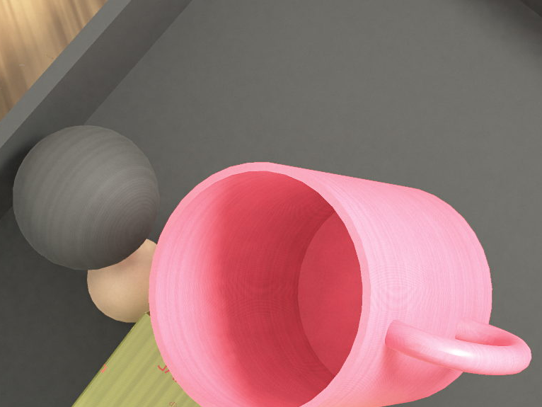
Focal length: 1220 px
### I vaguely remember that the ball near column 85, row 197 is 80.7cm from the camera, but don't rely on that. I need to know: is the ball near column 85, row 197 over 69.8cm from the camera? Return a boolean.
False

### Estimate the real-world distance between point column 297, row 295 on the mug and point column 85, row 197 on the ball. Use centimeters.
10.2cm.

